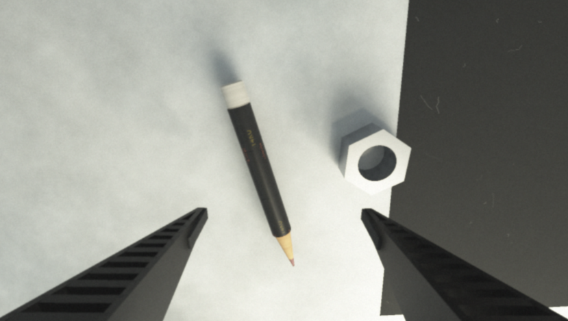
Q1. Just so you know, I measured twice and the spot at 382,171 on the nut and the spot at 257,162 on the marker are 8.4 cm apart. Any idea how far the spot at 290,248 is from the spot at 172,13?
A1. 17.5 cm

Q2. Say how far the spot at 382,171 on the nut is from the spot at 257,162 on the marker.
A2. 8.4 cm

